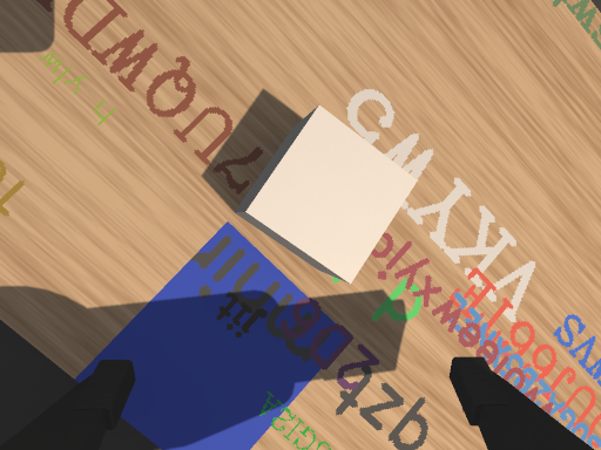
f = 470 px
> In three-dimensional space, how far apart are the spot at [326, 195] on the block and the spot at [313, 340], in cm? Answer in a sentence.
A straight line from the spot at [326, 195] on the block to the spot at [313, 340] would be 5.5 centimeters long.
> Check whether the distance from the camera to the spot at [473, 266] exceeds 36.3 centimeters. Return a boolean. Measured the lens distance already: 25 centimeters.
false
